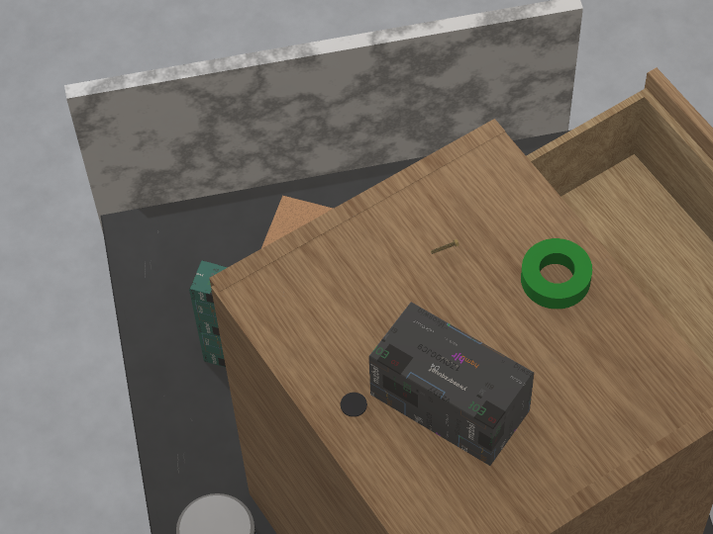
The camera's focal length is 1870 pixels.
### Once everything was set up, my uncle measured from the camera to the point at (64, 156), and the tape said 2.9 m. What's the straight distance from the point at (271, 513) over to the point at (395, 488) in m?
0.41 m

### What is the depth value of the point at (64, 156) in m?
2.9 m

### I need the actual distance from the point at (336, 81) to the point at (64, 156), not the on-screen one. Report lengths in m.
0.93 m

